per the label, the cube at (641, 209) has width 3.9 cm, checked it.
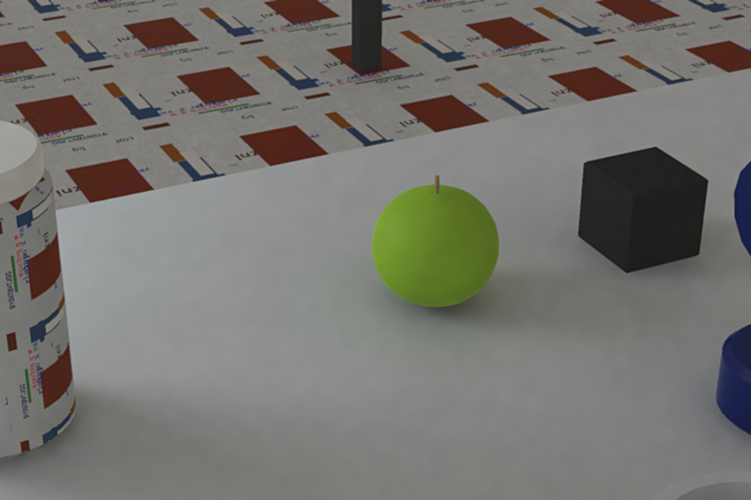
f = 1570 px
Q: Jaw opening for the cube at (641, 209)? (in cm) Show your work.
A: Real size = 3.9 cm (as stated)
No estimate is needed, so the answer is 3.9 cm.
